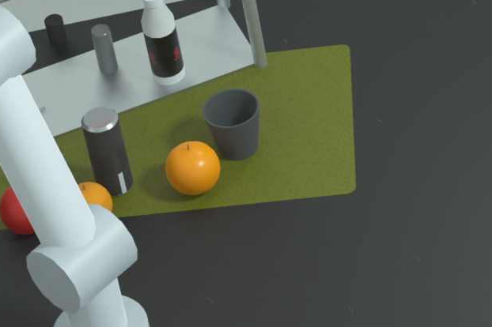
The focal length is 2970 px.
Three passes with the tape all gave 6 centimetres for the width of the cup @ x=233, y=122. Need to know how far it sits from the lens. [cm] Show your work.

Actual span = 6.0 cm (as stated)
Edges: (207, 124), (259, 124)
Span in the image = 259 - 207 = 52 px
Depth = focal length * actual span / span in the image = 2970 * 6.0 / 52 = 342.7 cm
